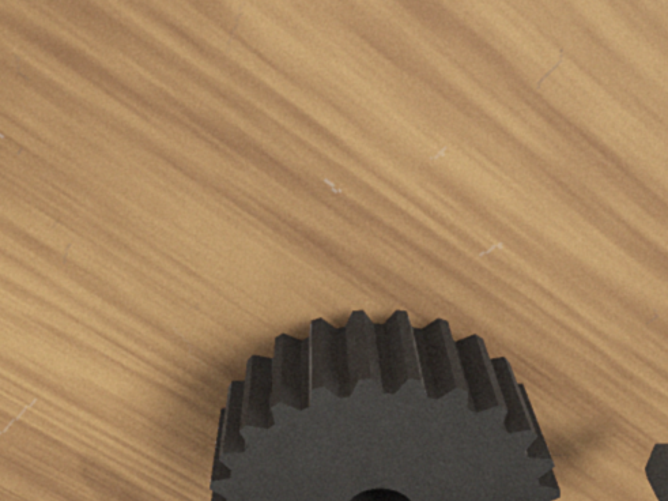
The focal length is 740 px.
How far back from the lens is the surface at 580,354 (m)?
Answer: roughly 0.11 m
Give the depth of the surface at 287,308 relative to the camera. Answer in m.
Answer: roughly 0.105 m
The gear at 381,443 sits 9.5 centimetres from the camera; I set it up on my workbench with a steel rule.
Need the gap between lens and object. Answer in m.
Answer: 0.095 m
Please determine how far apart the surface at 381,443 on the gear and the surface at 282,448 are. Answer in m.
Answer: roughly 0.013 m
